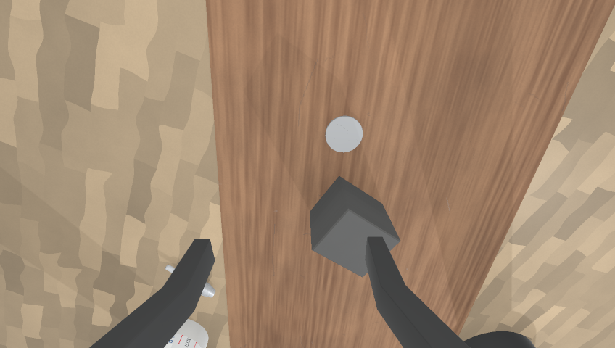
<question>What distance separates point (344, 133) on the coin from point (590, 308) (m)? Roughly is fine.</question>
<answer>They're about 0.29 m apart.</answer>
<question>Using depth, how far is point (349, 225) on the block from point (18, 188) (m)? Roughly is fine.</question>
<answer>Looks like 0.23 m.</answer>
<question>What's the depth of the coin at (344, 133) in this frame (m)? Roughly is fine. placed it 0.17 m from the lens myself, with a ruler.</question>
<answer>Using the given value, 0.17 m.</answer>
